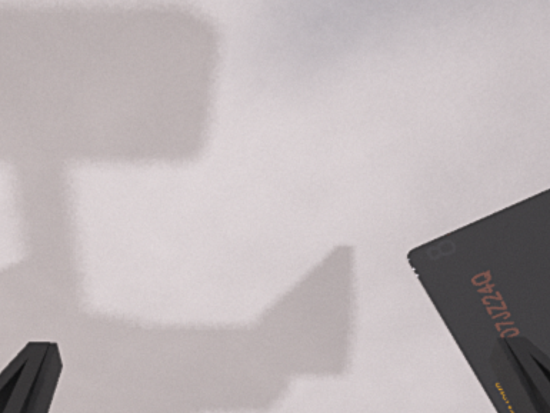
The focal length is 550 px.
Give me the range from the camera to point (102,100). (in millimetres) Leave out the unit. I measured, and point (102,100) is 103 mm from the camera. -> 103
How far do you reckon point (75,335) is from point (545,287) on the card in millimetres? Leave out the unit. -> 114
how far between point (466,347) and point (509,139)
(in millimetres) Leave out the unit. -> 59
